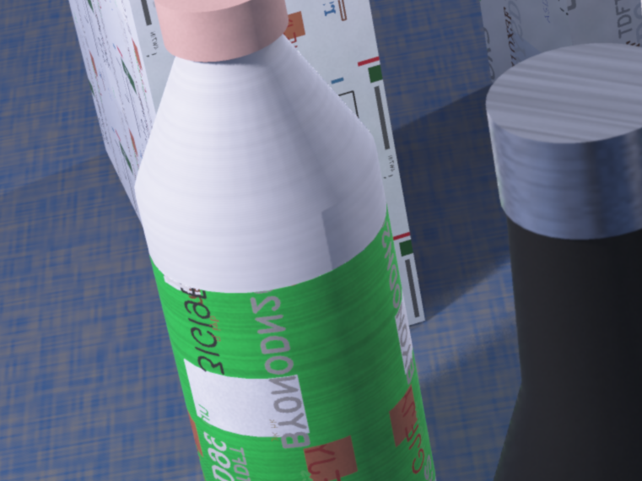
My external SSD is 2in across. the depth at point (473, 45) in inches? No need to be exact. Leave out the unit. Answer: 35
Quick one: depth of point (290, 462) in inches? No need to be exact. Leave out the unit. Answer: 24
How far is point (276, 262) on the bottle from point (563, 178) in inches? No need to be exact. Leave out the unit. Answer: 9
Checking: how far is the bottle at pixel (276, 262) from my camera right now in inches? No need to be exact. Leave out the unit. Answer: 23
